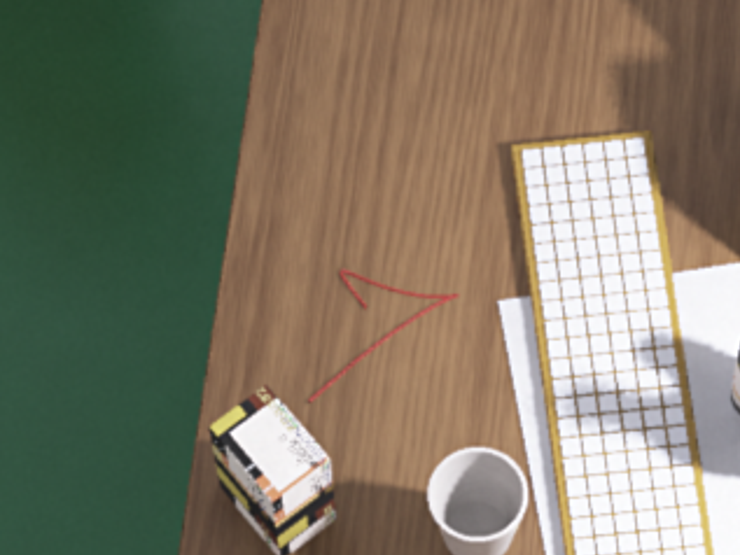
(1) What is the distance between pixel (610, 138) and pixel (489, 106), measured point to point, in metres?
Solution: 0.12
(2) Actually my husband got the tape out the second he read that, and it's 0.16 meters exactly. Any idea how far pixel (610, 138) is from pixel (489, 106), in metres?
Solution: 0.16
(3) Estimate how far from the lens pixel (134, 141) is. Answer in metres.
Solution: 5.74
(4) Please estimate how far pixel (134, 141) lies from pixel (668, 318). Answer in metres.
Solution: 1.72
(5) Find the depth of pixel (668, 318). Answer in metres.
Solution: 4.22
